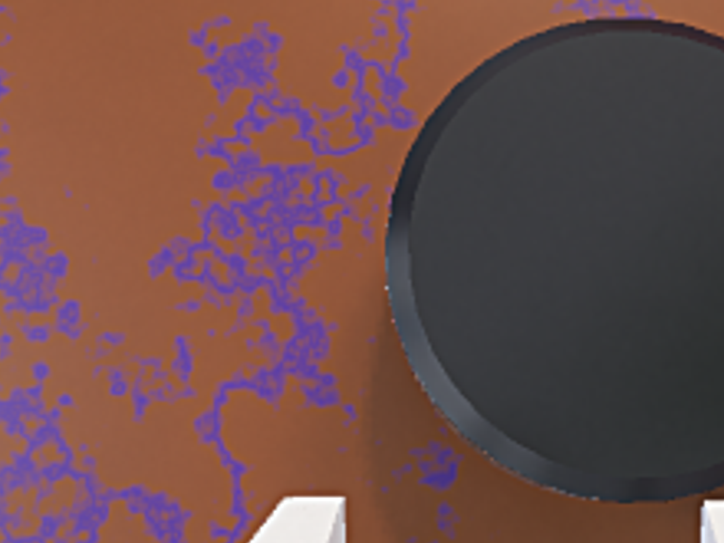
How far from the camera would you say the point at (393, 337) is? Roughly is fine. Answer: 0.25 m.
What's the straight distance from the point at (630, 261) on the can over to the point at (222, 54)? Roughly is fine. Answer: 0.1 m.
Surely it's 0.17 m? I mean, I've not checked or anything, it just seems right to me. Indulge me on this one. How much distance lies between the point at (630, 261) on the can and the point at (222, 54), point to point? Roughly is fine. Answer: 0.1 m.
